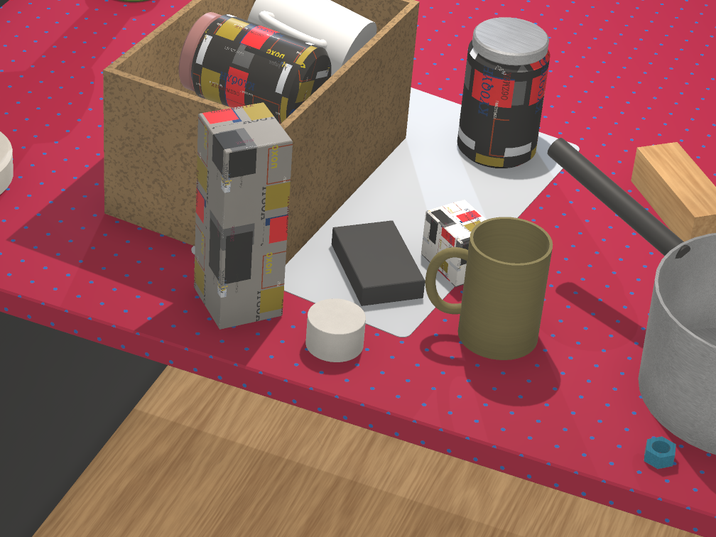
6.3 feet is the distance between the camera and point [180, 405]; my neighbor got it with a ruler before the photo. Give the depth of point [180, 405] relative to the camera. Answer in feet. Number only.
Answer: 6.3
